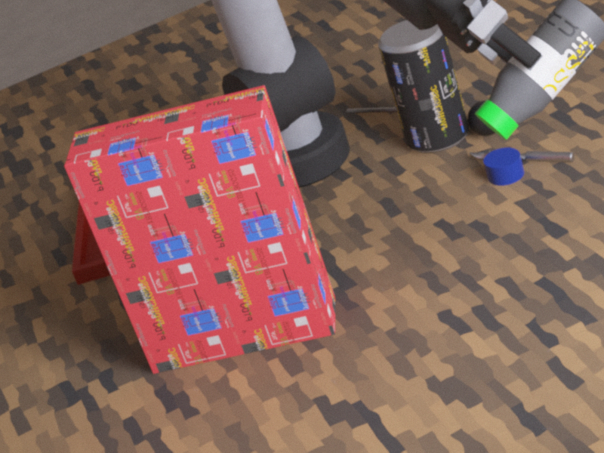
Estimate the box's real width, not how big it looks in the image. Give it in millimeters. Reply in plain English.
The box: about 170mm.
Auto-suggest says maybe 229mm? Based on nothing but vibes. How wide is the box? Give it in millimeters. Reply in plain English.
That'd be about 170mm.
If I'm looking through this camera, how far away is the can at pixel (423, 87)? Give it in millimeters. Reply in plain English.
The camera is 1371mm from the can at pixel (423, 87).
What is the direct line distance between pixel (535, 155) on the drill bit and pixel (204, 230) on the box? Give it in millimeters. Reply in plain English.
Estimated: 362mm.
